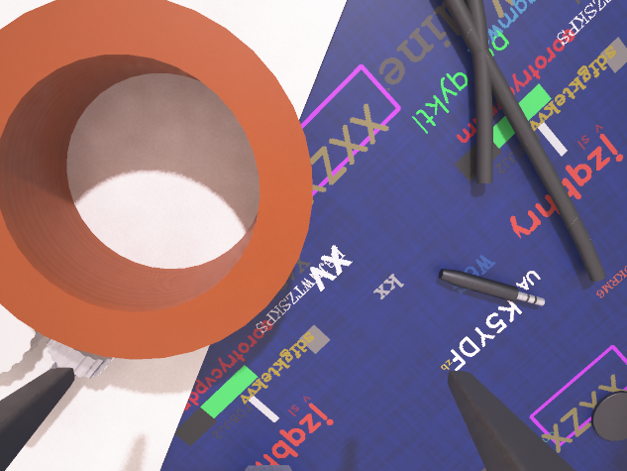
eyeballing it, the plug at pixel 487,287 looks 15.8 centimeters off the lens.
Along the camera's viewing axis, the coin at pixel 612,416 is 22.7 centimeters out.
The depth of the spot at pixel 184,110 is 18.6 centimeters.
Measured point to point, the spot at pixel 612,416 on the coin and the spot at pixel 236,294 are 19.2 centimeters apart.
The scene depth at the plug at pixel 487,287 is 20.5 centimeters.
